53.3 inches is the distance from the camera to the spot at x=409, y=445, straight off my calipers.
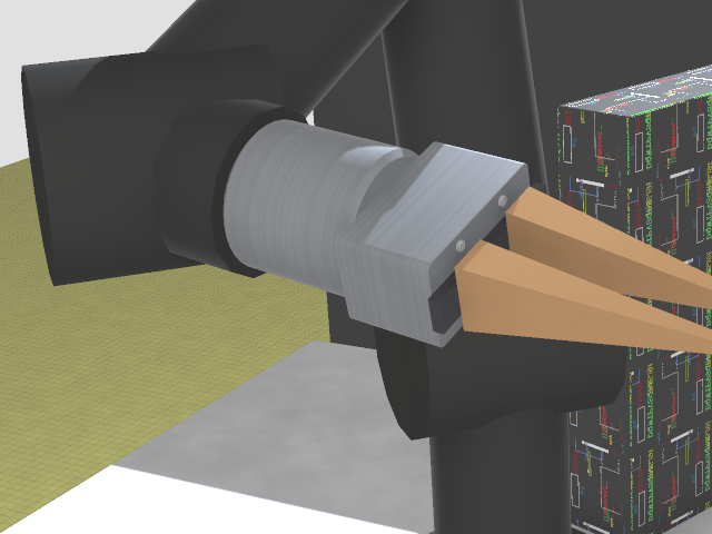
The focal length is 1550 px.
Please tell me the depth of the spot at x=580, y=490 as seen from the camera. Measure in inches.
46.4 inches.
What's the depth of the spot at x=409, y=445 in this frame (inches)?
53.3 inches.
